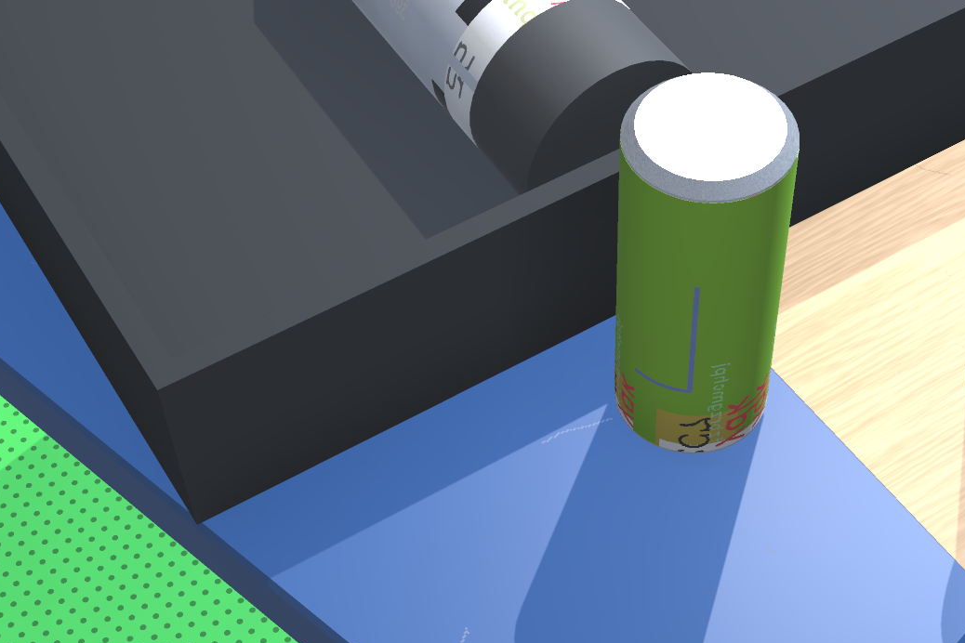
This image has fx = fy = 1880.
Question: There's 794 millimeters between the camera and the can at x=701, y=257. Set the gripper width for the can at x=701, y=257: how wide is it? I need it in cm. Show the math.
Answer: Distance from the camera = 79.4 cm (as stated)
Endpoints: (617, 259), (782, 267)
Size in the image = √((782 - 617)² + (267 - 259)²) = 165 px
True size = distance from the camera · size in the image / focal length = 79.4 · 165 / 1880 = 7.0 cm
